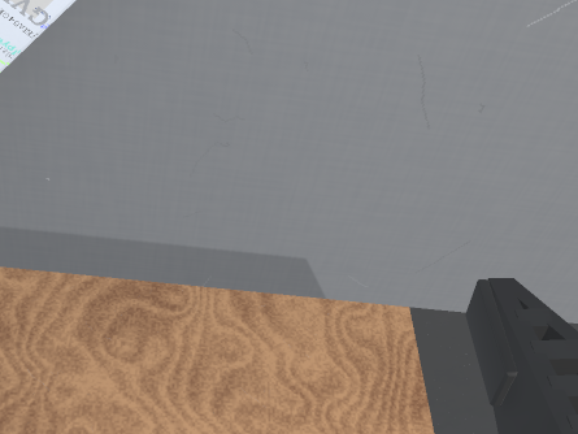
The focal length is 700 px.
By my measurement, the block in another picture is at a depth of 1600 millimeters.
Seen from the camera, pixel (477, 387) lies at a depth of 1786 millimeters.
